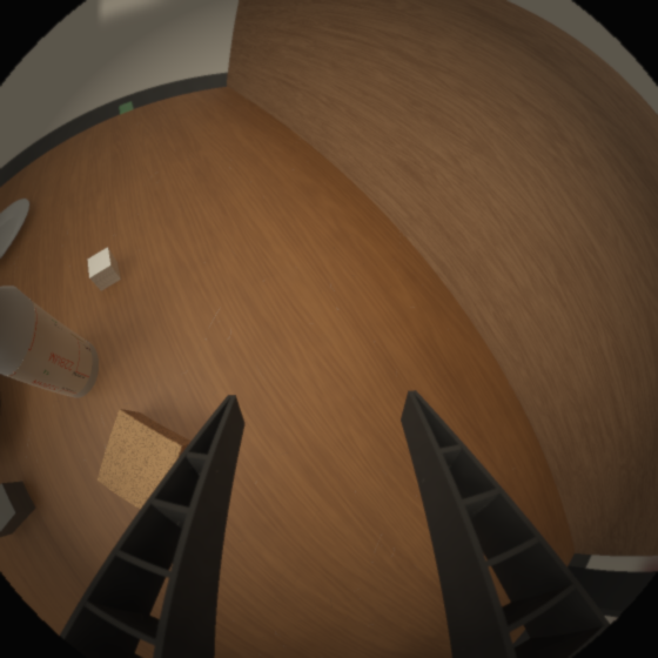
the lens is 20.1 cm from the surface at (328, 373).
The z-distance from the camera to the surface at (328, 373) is 20.1 cm.
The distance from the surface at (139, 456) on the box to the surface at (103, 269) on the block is 15.6 cm.
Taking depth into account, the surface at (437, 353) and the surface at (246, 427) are 18.9 cm apart.
